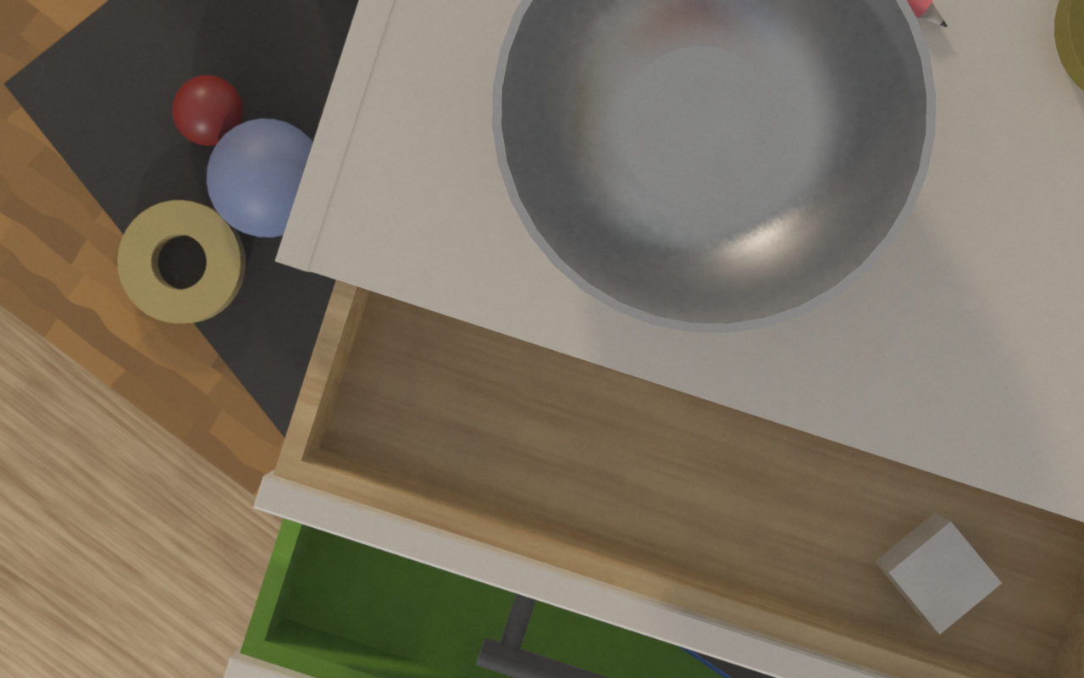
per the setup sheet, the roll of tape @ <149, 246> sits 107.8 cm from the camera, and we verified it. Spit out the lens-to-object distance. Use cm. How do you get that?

Distance from the camera = 107.8 cm, as given
Answer: 107.8 cm
